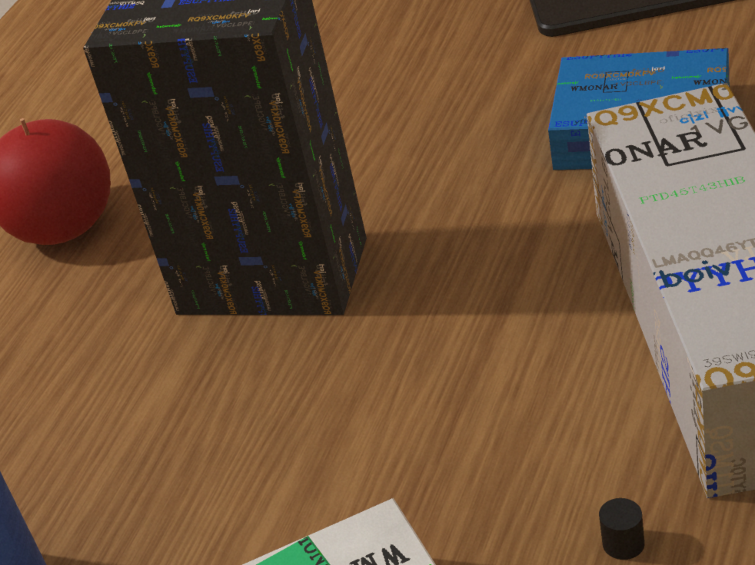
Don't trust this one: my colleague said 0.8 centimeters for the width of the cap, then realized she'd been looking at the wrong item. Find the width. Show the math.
Distance from the camera ~ 59.4 cm
Edges: (600, 530), (643, 526)
Size in pixels = sqrt((643 - 600)**2 + (530 - 526)**2) = 43 px
Focal length ~ 1470 px
True size = distance from the camera * size in pixels / focal length = 59.4 * 43 / 1470 = 1.7 cm
